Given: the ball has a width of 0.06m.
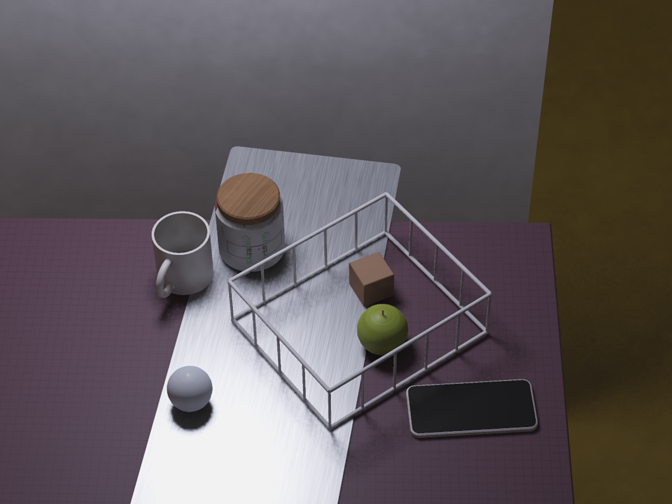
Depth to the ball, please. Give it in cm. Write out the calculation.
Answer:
Actual size ≈ 6.0 cm (your figure)
Edges: (166, 388), (212, 388)
Apparent size = 212 − 166 = 46 px
Focal length ≈ 1700 px
Depth = focal length × actual size / apparent size = 1700 × 6.0 / 46 = 221.7 cm
